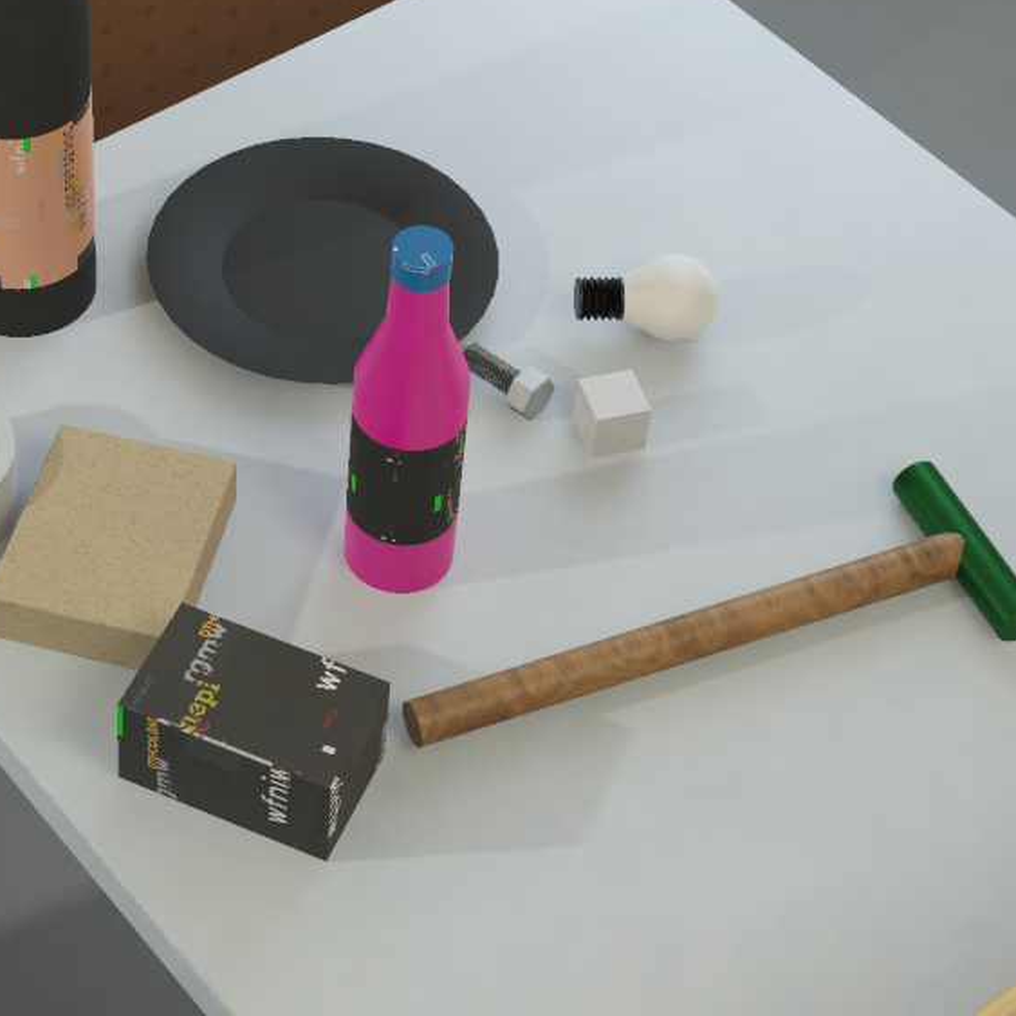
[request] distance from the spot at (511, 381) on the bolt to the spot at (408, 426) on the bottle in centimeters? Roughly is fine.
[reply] ~19 cm
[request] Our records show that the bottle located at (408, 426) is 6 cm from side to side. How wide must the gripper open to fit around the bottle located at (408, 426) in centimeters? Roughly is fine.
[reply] I'll go with the given 6 cm.
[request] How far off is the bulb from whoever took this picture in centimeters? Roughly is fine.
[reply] 176 cm.
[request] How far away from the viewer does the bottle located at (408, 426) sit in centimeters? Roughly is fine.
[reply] Depth: 156 cm.
